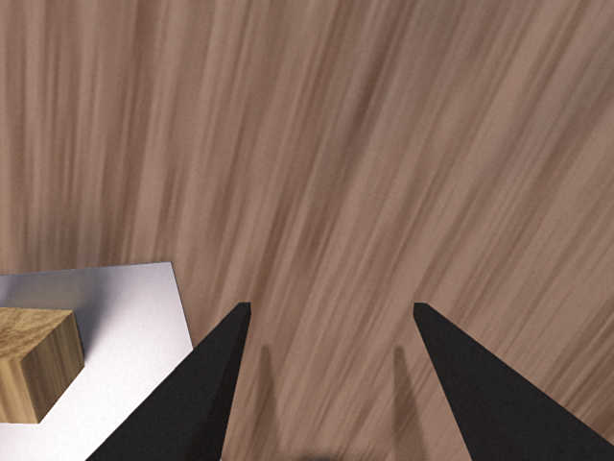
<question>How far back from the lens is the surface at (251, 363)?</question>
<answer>18.3 centimetres.</answer>
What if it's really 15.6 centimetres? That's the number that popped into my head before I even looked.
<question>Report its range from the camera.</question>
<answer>18.3 centimetres.</answer>
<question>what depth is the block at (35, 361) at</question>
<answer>14.5 centimetres.</answer>
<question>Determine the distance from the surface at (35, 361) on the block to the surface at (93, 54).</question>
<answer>12.6 centimetres.</answer>
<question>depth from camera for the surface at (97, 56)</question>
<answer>12.9 centimetres.</answer>
